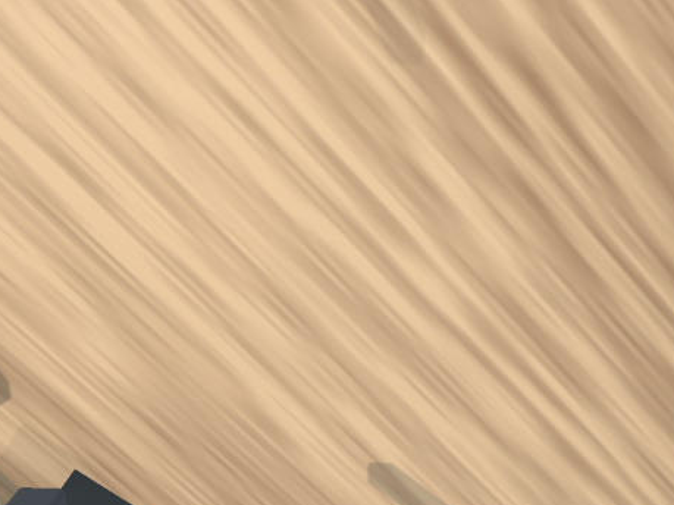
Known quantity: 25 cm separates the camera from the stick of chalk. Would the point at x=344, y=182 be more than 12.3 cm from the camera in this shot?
Yes.

